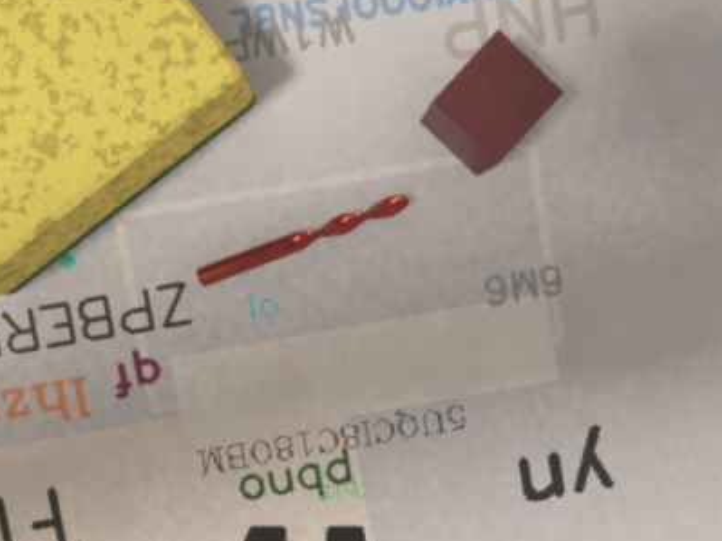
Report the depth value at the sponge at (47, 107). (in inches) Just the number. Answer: 7.4
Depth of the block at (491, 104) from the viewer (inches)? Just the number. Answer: 7.9
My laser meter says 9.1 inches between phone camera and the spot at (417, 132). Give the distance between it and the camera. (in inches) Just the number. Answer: 9.1
